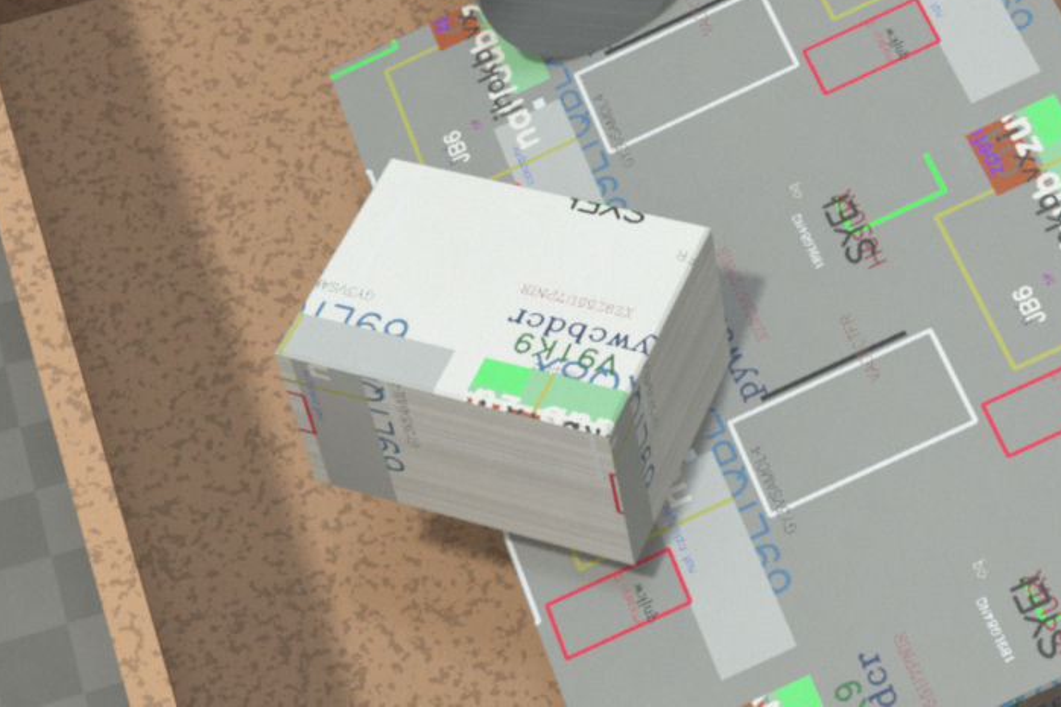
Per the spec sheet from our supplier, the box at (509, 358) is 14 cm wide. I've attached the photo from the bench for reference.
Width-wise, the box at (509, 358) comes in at 14 cm.
